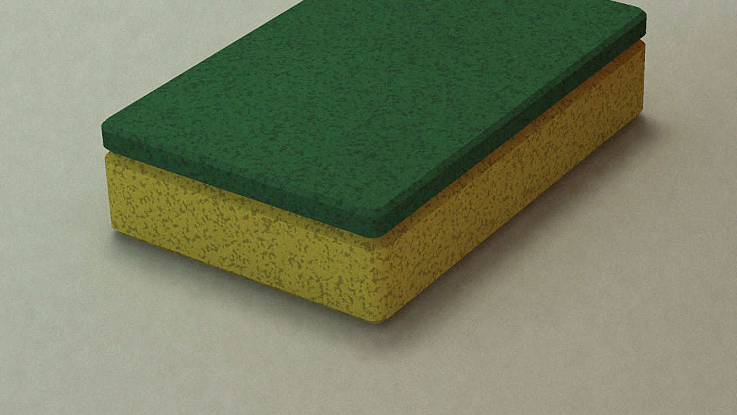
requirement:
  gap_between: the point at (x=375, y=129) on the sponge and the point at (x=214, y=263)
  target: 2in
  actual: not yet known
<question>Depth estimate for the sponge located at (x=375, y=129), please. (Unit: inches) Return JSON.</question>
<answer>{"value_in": 16.3}</answer>
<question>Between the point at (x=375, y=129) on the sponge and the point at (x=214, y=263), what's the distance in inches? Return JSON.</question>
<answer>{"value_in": 1.6}</answer>
